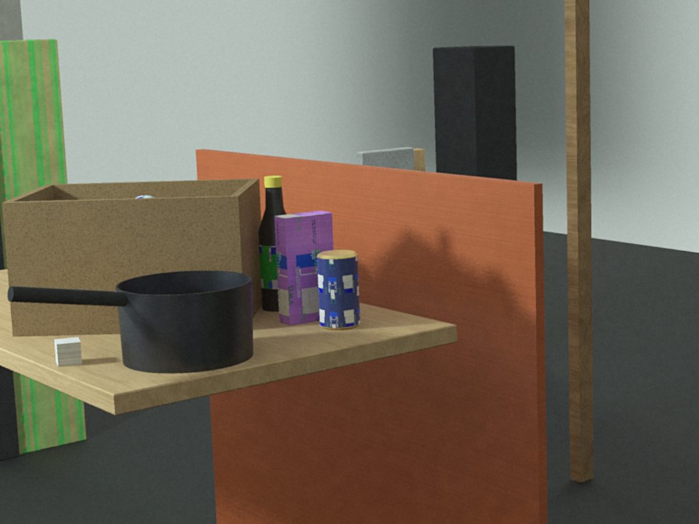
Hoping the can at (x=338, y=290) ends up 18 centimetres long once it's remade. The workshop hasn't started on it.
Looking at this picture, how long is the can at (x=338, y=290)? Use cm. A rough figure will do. The longest visible dimension of the can at (x=338, y=290) is 13 centimetres.
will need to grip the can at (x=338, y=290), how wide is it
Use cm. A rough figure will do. The can at (x=338, y=290) has a width of 6 centimetres.
